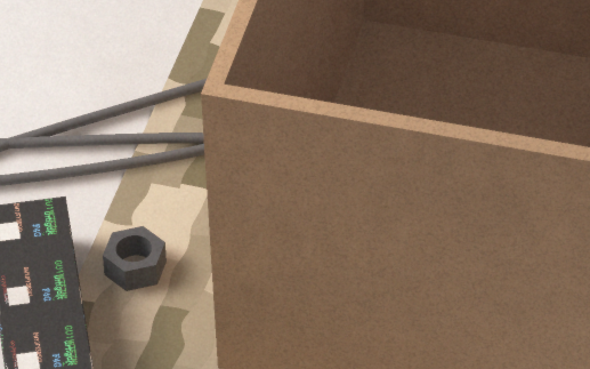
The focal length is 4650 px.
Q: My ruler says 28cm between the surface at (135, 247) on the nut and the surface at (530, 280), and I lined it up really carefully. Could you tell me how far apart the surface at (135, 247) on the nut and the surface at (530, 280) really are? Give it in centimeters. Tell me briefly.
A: 28cm
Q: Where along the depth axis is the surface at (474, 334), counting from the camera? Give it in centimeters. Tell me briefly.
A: That's 251cm.
